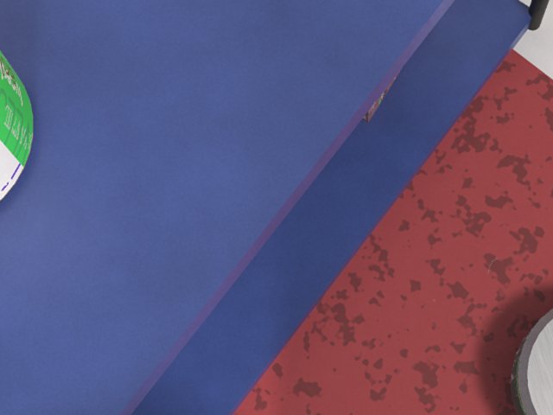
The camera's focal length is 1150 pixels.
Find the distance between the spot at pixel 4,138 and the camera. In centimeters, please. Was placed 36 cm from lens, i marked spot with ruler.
36 cm.
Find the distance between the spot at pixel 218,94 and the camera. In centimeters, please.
39.1 cm.
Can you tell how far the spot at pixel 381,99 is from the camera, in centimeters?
Depth: 58.2 cm.
